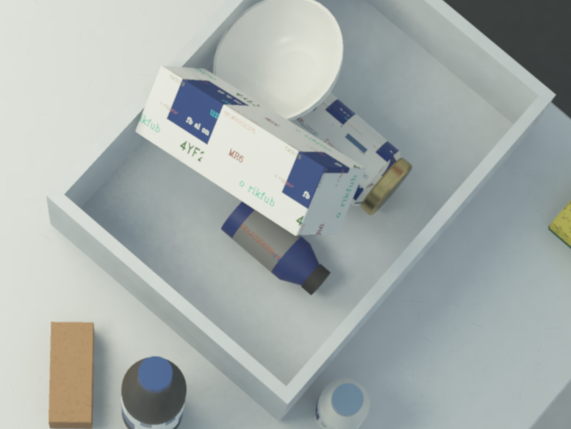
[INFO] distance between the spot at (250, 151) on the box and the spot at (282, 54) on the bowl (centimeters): 18
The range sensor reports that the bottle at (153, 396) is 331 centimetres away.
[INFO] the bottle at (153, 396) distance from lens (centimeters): 331
